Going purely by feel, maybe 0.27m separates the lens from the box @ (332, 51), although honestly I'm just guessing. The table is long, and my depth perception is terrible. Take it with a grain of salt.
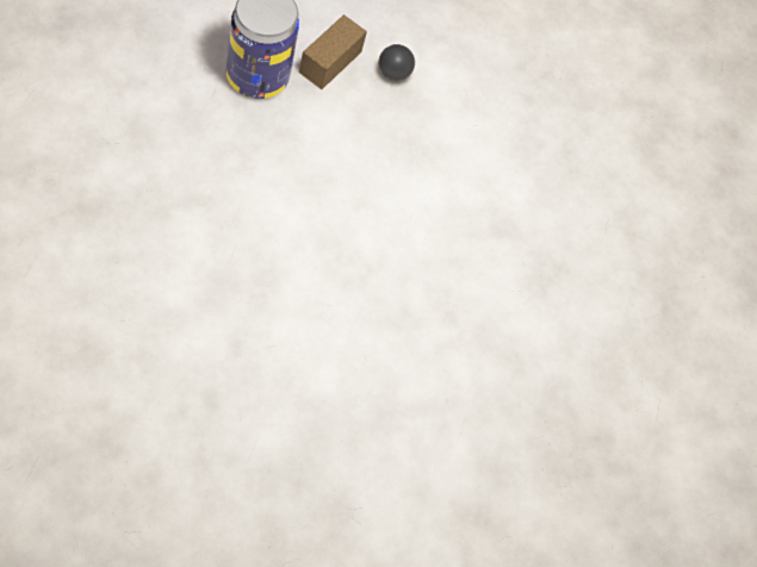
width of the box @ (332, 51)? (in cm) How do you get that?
Distance from the camera ≈ 135.9 cm
Endpoints: (318, 37), (346, 66)
Size in the image = √((346 − 318)² + (66 − 37)²) = 40 px
Focal length ≈ 1190 px
Actual size = distance from the camera × size in the image ÷ focal length = 135.9 × 40 ÷ 1190 = 4.6 cm
